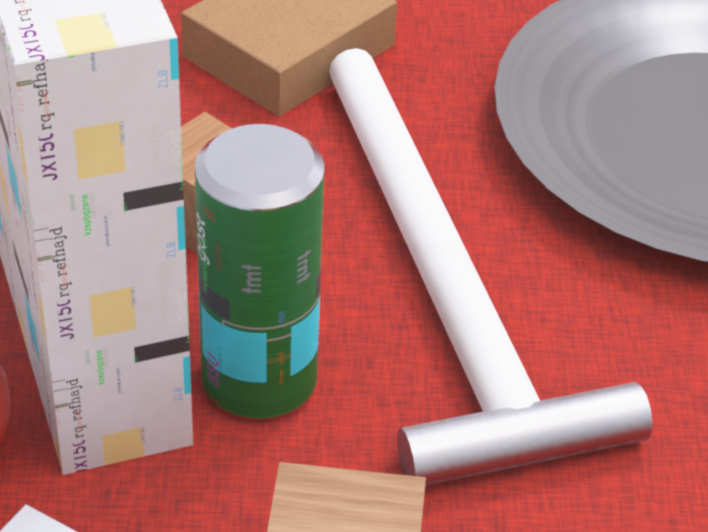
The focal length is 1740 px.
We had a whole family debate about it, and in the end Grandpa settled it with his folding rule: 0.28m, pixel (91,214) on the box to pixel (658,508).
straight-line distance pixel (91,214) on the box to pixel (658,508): 0.28m
